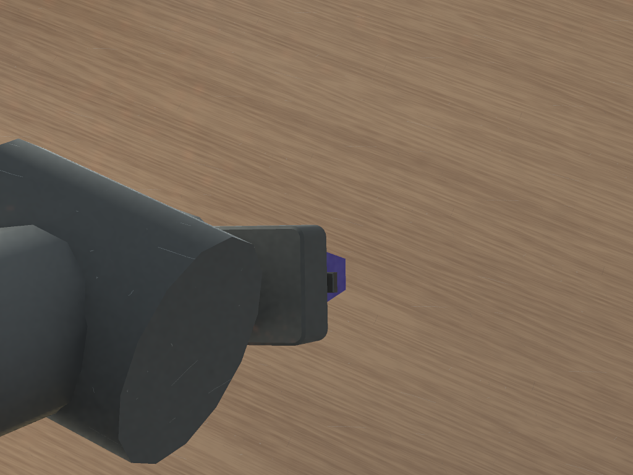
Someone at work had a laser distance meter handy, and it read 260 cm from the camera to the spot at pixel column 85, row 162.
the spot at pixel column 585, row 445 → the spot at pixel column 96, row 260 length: 163 cm.
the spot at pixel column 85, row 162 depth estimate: 260 cm.
